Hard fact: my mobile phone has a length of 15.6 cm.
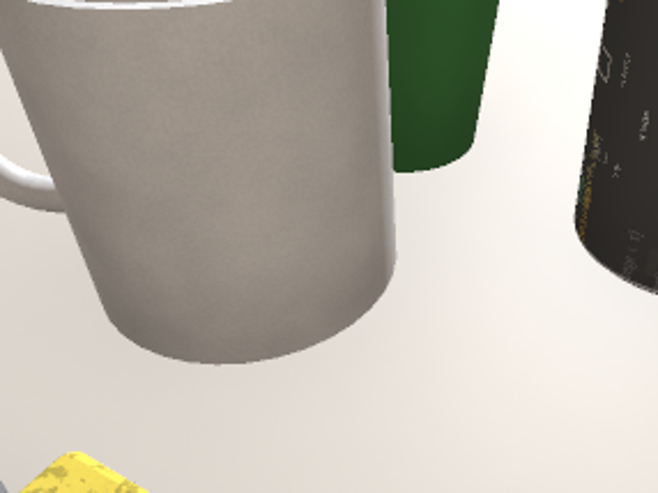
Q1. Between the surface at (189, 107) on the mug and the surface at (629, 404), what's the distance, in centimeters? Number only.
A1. 12.2

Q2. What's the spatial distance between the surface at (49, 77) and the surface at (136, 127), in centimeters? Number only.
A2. 1.9

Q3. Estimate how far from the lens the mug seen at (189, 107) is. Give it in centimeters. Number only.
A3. 15.1

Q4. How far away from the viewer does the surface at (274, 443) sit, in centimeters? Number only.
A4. 17.5

